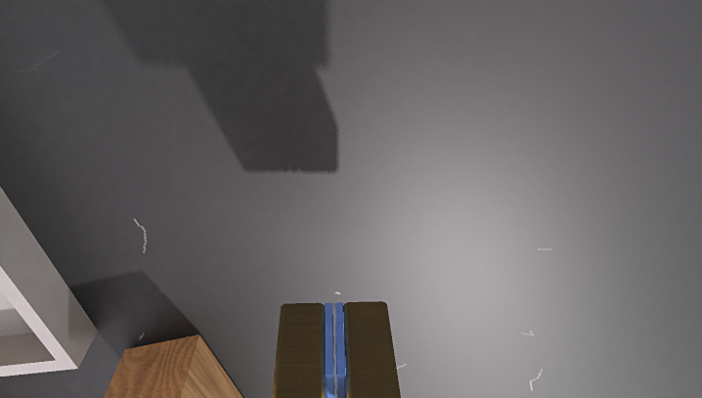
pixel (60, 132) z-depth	16 centimetres
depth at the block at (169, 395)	19 centimetres
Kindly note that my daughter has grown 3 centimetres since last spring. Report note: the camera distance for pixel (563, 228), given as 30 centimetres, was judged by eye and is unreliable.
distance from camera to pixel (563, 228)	19 centimetres
